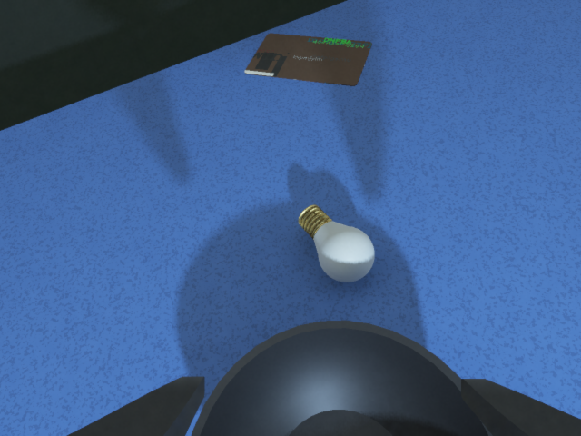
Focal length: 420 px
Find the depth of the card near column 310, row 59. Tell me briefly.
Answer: The depth is 31.9 centimetres.
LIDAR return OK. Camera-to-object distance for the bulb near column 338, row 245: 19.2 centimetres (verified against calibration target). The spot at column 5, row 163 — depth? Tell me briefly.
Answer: That's 28.8 centimetres.
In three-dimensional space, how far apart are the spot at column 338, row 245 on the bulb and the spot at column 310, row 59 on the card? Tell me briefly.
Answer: 18.4 centimetres
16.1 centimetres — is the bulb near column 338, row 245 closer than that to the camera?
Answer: No.
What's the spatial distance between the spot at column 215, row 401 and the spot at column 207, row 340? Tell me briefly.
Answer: I get 5.5 centimetres.
